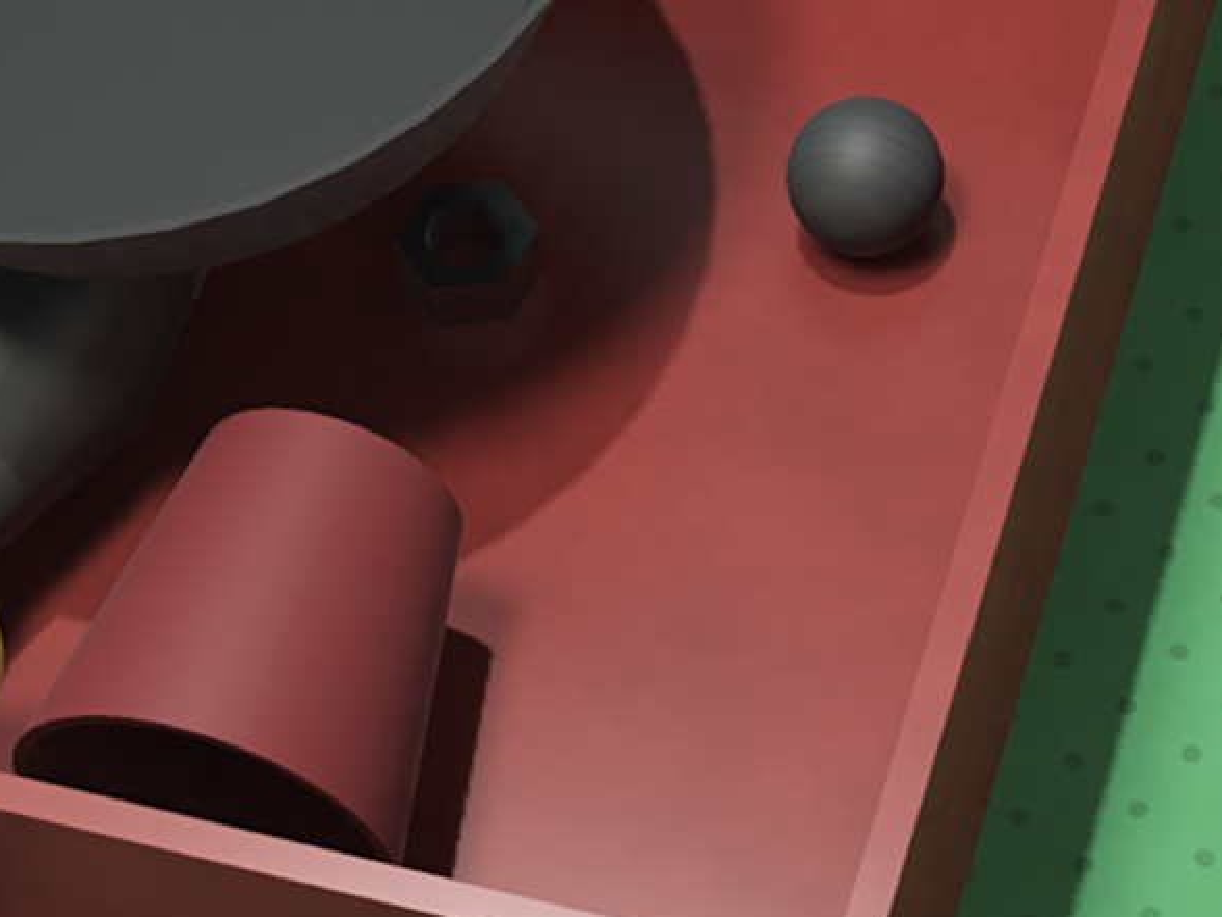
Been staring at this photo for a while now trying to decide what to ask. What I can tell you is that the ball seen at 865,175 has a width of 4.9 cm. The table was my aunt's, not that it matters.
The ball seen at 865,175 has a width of 4.9 cm.
